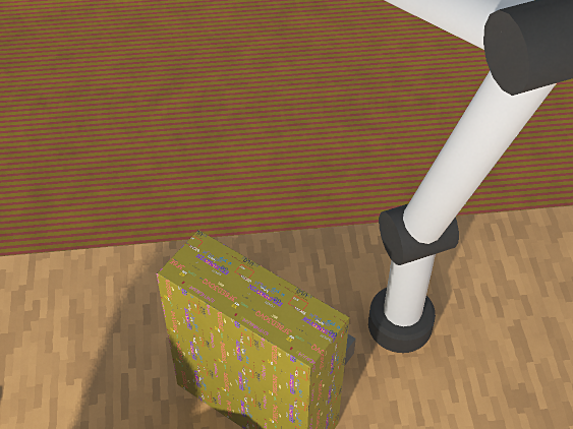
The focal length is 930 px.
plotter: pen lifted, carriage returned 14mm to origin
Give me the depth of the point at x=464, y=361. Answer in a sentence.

The point at x=464, y=361 sits about 1004mm away.

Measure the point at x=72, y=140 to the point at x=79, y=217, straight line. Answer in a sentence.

I'd say 250mm.

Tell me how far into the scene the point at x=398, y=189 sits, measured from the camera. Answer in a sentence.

The point at x=398, y=189 sits about 2258mm away.

